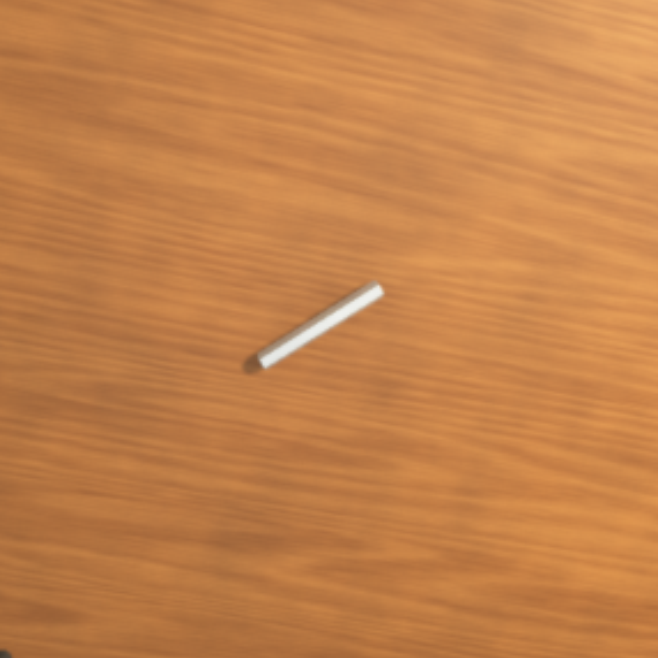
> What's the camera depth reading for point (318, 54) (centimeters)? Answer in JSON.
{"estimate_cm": 34.6}
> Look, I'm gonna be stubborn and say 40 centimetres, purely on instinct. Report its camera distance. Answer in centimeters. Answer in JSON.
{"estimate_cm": 34.6}
